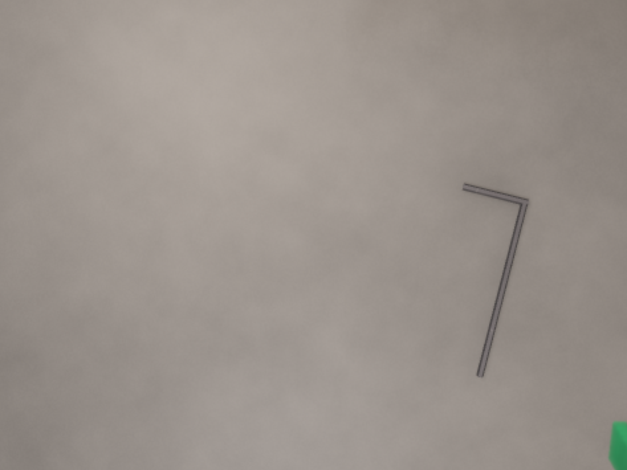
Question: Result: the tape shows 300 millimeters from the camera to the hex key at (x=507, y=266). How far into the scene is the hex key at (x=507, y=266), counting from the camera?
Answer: According to the information above, 300 millimeters.

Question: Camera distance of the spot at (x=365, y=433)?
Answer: Depth: 312 millimeters.

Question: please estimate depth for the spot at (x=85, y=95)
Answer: 333 millimeters from the camera.

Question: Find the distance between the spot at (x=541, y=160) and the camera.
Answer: Depth: 301 millimeters.

